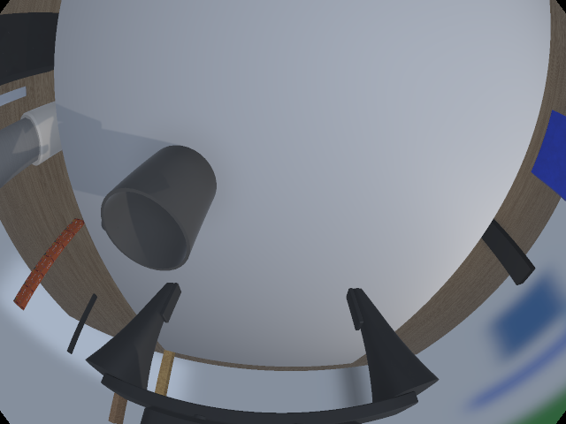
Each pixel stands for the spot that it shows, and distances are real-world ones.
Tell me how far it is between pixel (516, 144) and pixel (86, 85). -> 60.8 centimetres.
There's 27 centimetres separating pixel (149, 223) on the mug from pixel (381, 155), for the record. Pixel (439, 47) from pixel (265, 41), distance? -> 18.4 centimetres.
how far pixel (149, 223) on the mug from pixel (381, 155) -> 27 centimetres.
